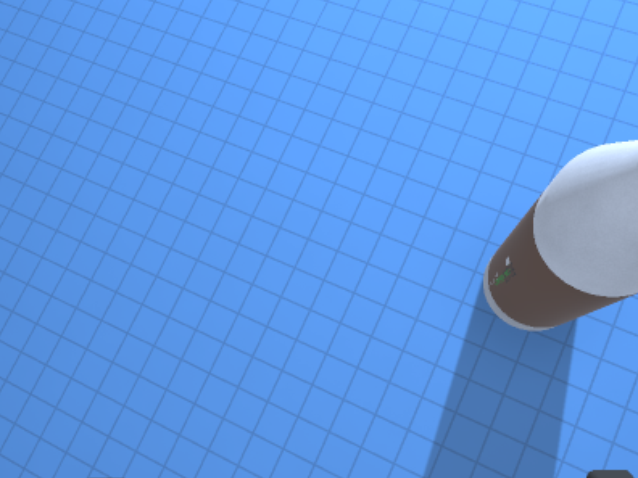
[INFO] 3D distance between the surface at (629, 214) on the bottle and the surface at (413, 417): 18.4 centimeters.
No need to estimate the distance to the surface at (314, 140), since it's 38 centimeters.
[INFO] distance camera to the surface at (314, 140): 38 centimeters.
